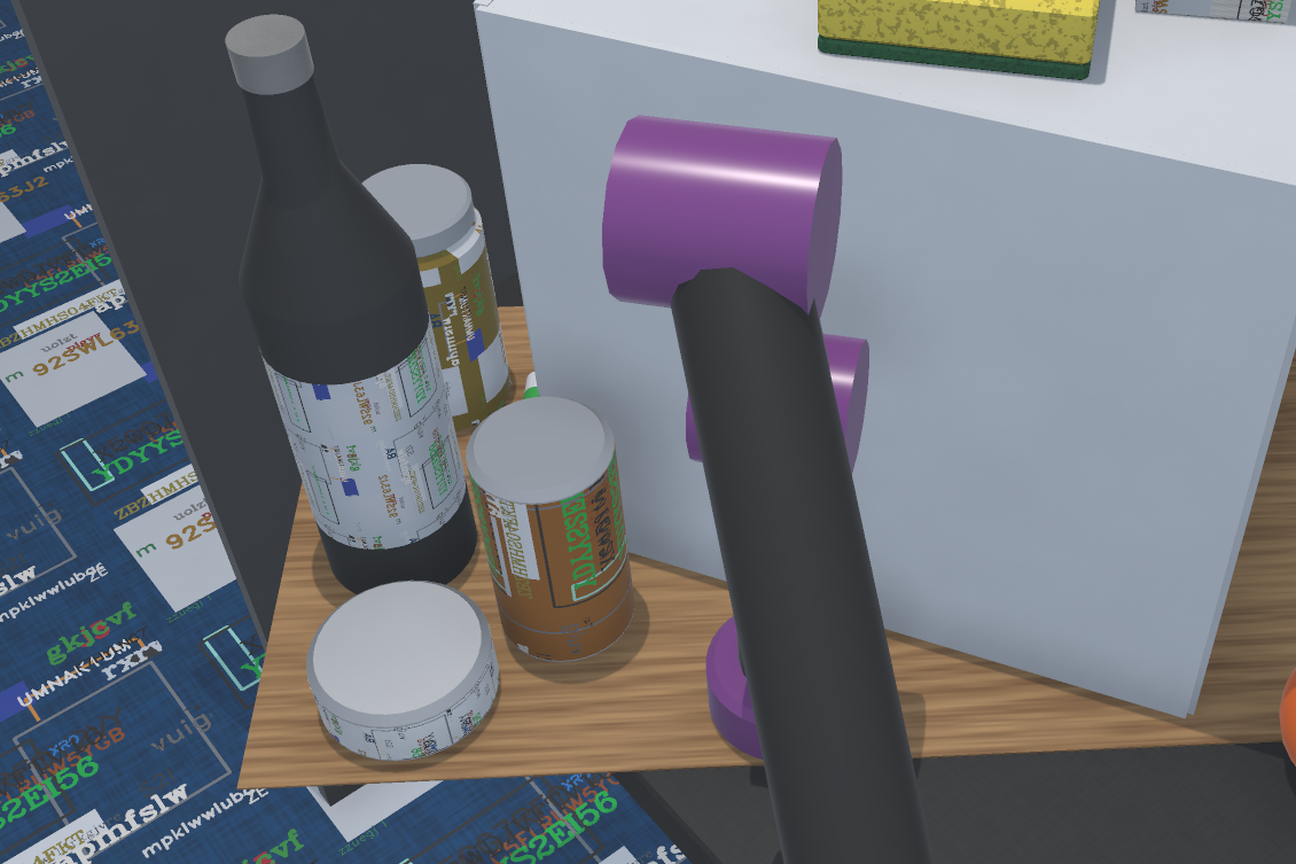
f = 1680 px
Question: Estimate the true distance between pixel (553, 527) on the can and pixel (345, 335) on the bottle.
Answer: About 12.1 cm

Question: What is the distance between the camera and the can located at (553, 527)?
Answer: About 74 cm

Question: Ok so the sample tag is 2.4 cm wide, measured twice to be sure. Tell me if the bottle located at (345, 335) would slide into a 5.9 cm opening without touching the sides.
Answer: No

